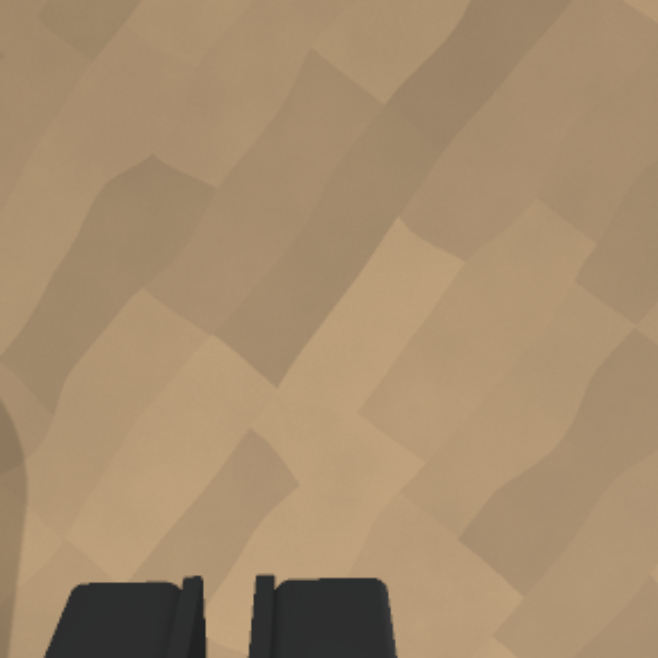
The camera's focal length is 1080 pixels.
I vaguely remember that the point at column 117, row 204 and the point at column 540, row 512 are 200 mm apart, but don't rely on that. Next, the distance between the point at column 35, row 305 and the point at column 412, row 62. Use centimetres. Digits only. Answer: 13.8
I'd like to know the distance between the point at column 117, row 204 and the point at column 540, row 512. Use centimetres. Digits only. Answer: 16.2
